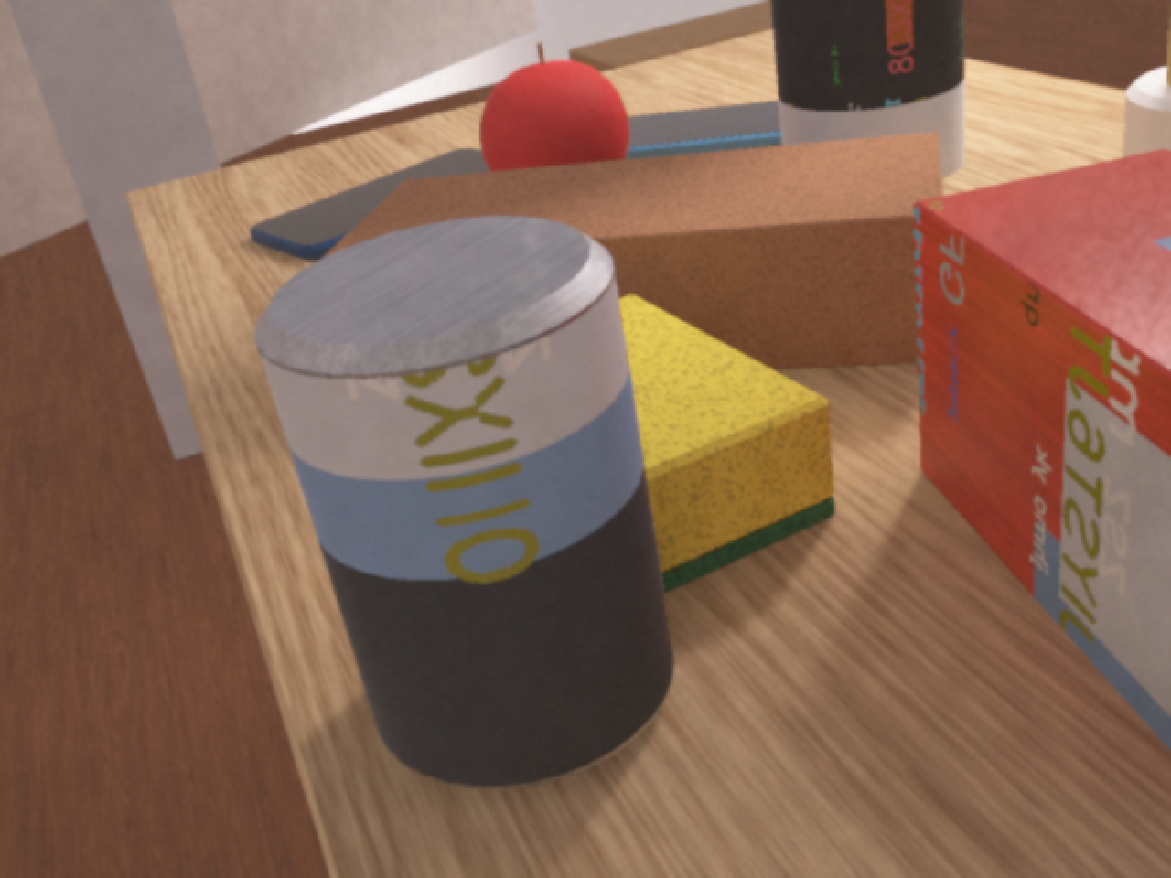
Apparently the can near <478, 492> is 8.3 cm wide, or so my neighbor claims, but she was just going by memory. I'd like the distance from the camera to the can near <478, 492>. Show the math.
Actual size ≈ 6.9 cm
Edges: (320, 545), (643, 464)
Size in the image = sqrt((643 - 320)^2 + (545 - 464)^2) = 333 px
Focal length ≈ 1220 px
Distance = focal length * actual size / size in the image = 1220 * 6.9 / 333 = 25.3 cm
